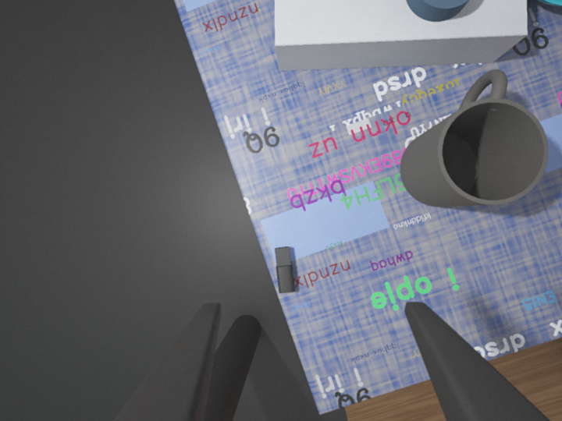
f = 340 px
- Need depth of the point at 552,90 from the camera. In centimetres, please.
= 32.7
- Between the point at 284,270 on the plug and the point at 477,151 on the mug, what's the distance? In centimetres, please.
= 21.4
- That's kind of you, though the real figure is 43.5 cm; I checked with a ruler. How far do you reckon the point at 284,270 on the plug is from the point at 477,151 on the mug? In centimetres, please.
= 43.5
